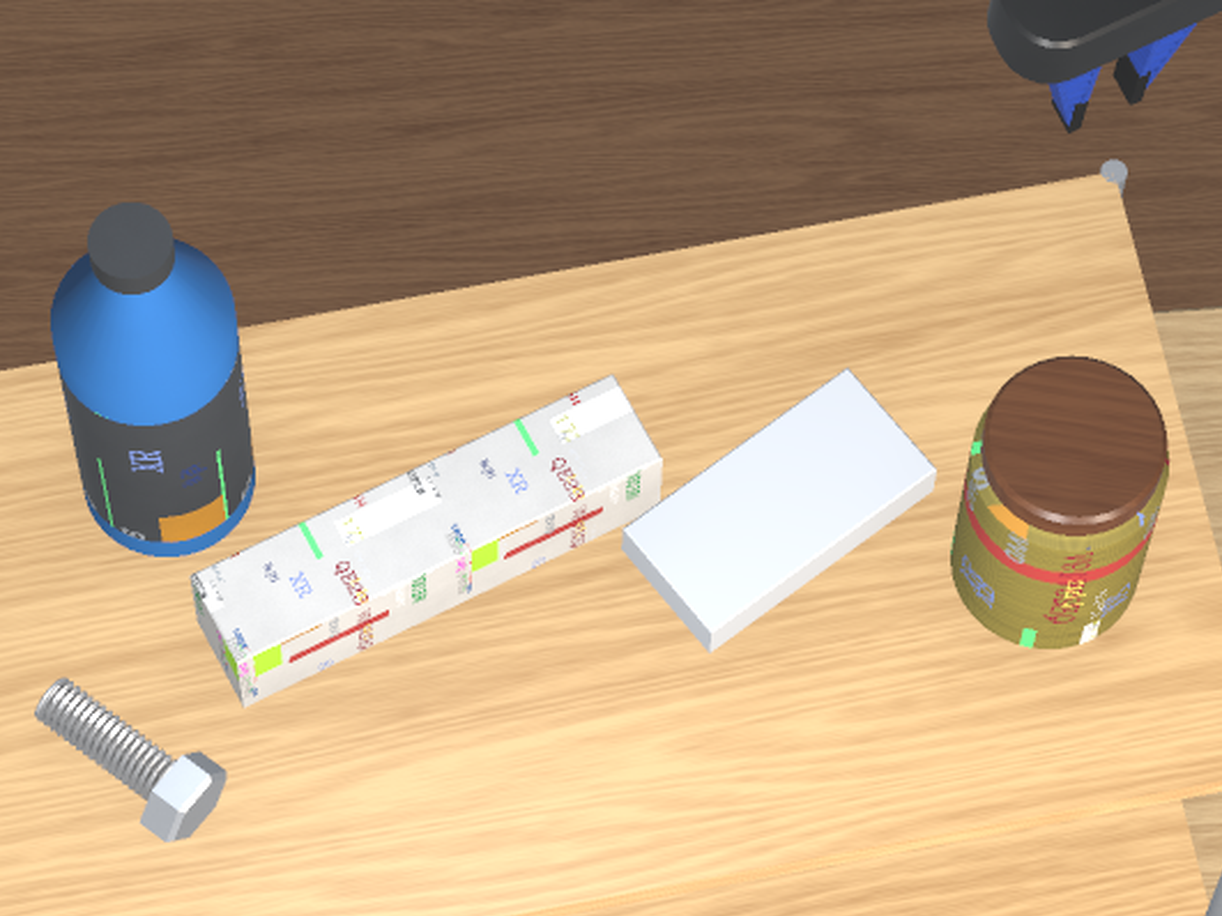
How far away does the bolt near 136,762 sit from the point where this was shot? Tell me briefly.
The depth is 1.88 m.
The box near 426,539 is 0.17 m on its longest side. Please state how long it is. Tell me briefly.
You said it's 0.17 m.
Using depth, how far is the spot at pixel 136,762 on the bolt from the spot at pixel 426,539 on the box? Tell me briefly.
0.13 m
